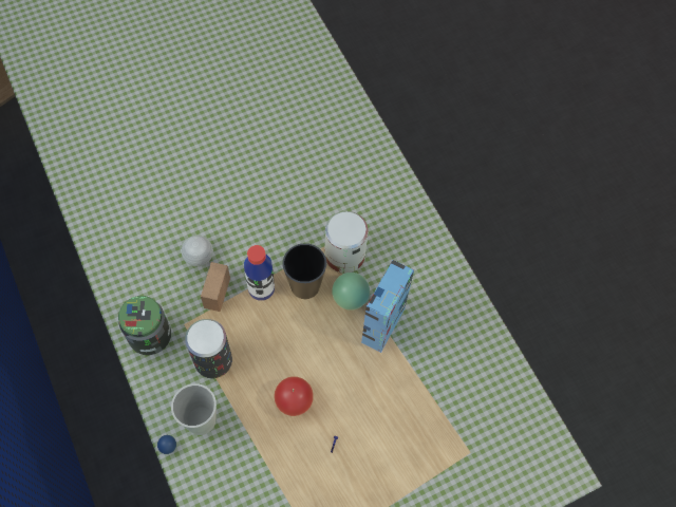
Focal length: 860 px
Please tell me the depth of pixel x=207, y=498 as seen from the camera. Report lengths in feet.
4.6 feet
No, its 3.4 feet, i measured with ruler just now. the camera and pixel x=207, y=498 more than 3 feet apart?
Yes
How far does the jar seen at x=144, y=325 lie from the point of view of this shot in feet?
3.4 feet
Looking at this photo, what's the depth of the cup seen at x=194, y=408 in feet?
3.5 feet
